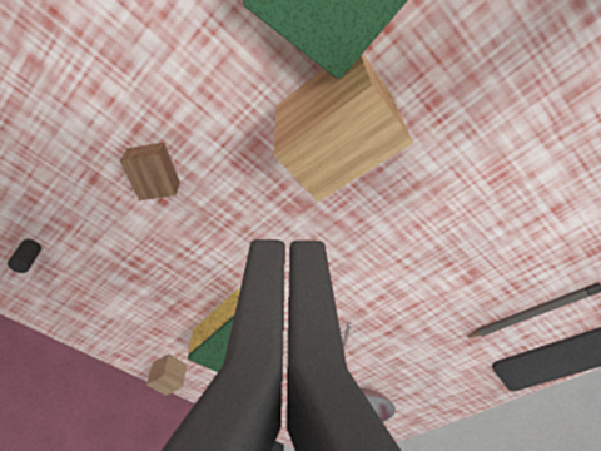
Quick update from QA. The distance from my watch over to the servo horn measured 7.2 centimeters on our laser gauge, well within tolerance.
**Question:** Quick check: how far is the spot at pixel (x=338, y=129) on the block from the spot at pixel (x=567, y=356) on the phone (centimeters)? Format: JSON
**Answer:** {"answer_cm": 43.5}

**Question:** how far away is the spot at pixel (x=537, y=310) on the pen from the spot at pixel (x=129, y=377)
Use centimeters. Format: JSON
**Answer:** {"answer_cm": 78.1}

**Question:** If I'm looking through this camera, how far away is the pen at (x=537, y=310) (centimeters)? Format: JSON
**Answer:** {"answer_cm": 46.2}

